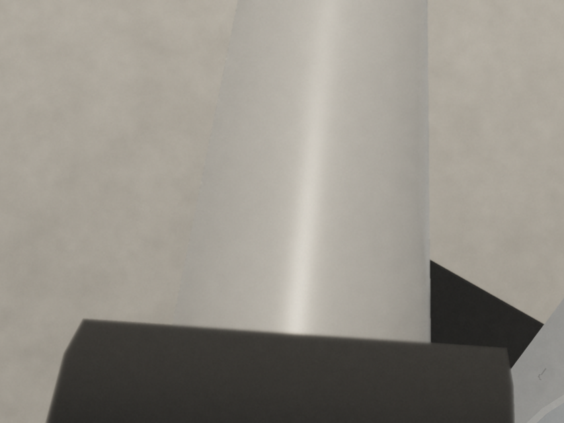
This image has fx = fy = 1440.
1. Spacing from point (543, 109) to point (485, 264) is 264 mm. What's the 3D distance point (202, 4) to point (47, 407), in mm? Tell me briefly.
668 mm
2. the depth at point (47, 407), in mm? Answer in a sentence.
That's 2016 mm.
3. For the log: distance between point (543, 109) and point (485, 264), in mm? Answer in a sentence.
It's 264 mm, as stated.
